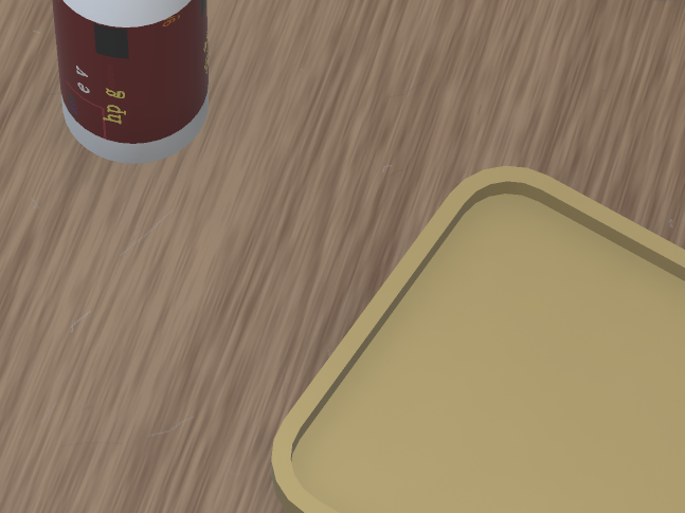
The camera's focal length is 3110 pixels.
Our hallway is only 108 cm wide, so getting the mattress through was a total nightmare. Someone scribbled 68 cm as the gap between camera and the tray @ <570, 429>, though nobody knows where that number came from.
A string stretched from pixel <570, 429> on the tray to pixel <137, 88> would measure 21 cm.
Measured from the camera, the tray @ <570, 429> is 119 cm away.
